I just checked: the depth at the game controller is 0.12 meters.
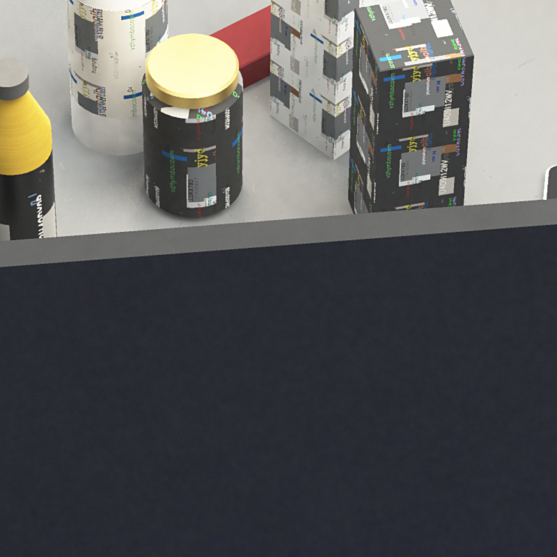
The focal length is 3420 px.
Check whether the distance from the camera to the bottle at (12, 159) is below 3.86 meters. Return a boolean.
true
